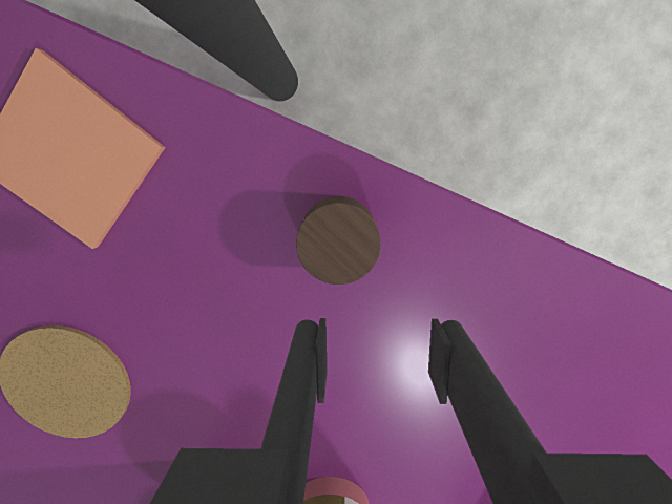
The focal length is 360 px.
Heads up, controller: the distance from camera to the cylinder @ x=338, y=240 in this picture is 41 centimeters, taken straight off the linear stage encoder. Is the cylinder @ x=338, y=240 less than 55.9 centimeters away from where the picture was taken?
yes
